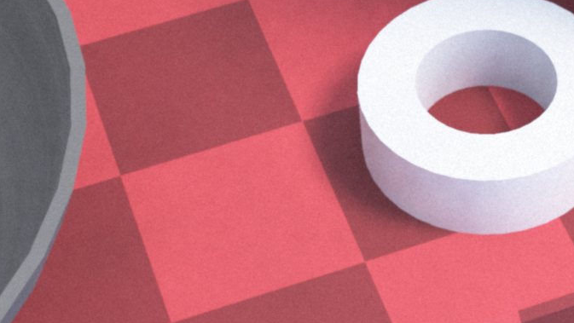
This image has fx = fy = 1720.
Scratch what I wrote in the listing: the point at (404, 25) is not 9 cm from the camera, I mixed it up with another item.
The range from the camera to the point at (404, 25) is 40 cm.
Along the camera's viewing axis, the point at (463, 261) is 37 cm out.
